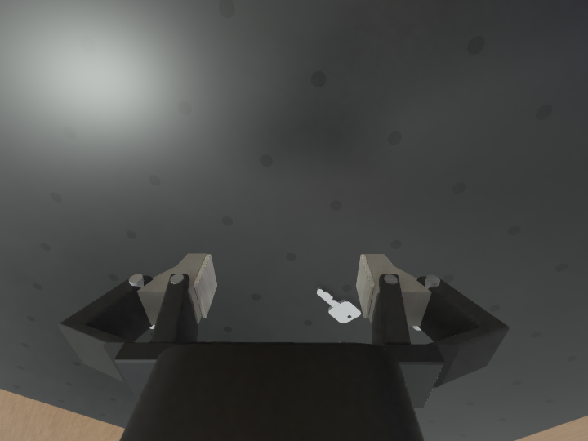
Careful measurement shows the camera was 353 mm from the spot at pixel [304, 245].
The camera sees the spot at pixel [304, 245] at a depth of 353 mm.
